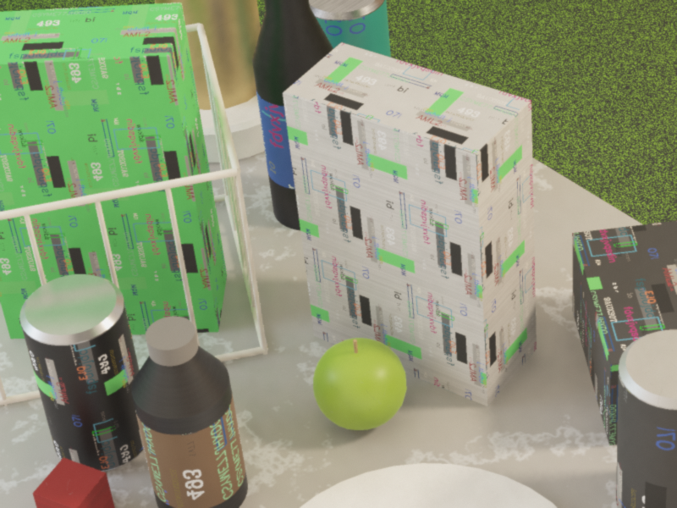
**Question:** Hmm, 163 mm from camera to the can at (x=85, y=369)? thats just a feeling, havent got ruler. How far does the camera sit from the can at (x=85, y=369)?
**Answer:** Around 1098 mm.

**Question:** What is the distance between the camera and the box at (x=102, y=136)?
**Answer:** The depth is 1151 mm.

